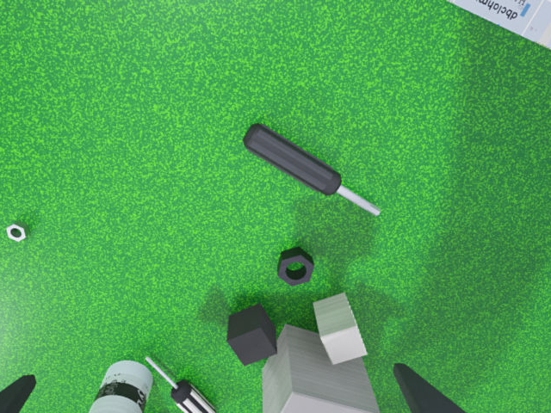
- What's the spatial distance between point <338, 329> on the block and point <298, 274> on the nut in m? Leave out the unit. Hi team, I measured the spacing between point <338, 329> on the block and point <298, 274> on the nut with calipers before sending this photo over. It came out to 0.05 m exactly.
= 0.05
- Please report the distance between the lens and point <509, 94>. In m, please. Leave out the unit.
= 0.258
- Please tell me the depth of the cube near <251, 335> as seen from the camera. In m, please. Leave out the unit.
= 0.293
